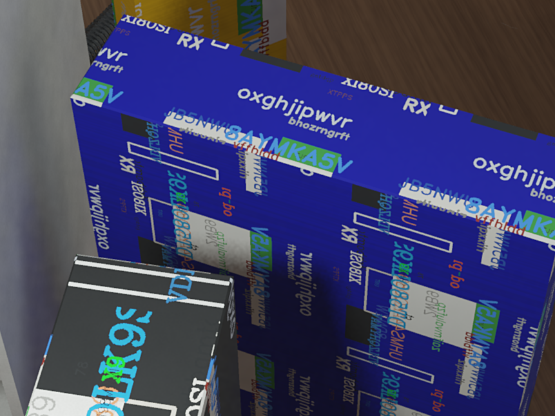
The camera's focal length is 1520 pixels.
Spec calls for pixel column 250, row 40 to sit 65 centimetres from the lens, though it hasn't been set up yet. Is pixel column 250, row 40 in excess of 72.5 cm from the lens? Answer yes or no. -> yes
